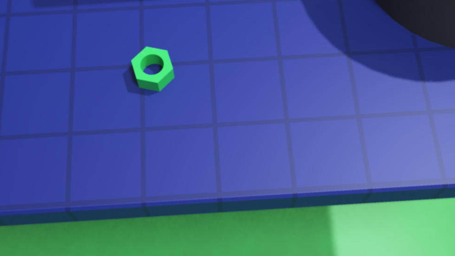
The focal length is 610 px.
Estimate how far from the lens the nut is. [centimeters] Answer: 43cm.
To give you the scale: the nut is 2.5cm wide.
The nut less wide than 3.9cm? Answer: Yes.
